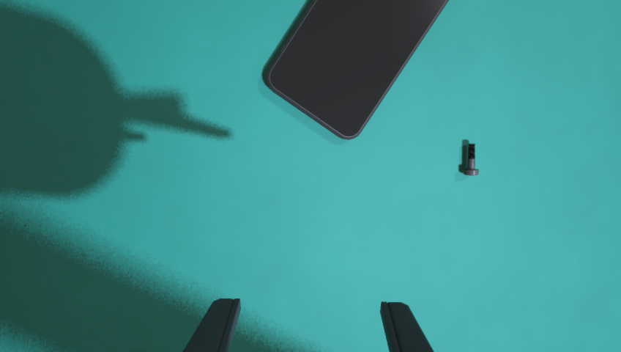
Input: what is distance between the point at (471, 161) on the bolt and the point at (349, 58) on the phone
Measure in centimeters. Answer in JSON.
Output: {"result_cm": 10.7}
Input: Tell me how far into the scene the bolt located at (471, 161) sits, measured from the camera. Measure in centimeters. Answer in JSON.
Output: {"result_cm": 23.8}
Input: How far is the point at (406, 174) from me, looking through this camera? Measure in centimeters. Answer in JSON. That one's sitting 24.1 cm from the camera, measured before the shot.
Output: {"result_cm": 24.1}
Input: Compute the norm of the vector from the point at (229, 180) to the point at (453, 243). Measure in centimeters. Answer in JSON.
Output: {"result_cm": 16.2}
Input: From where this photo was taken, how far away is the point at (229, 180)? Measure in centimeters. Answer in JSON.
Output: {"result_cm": 22.7}
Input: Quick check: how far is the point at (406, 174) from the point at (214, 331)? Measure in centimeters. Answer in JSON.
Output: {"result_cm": 17.8}
